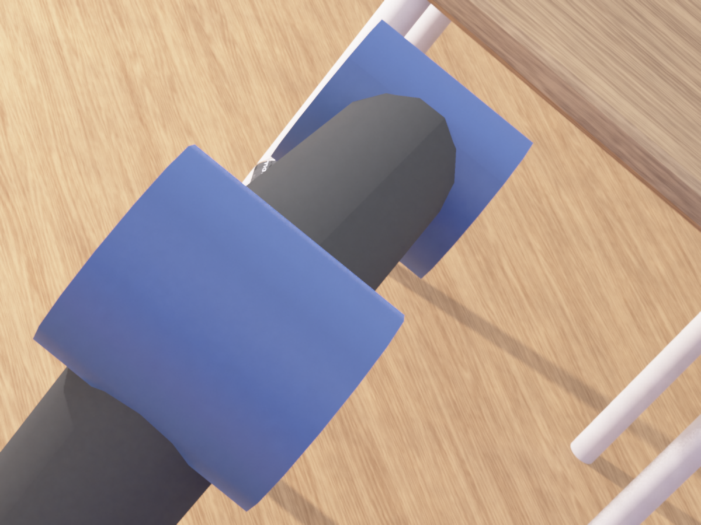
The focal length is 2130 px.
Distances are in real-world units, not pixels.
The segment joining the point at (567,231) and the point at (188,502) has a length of 163.1 cm.
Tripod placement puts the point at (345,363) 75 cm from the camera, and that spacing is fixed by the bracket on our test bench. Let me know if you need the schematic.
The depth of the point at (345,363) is 75 cm.
